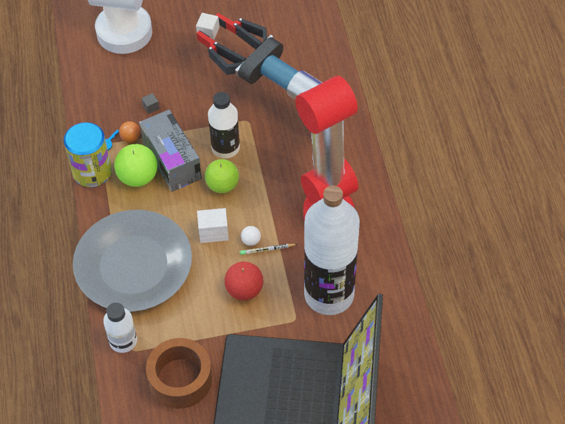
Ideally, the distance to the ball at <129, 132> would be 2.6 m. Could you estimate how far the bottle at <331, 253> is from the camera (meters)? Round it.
1.9

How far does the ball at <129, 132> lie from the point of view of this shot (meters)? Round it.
2.3

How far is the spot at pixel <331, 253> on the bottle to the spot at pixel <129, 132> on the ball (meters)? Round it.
0.6

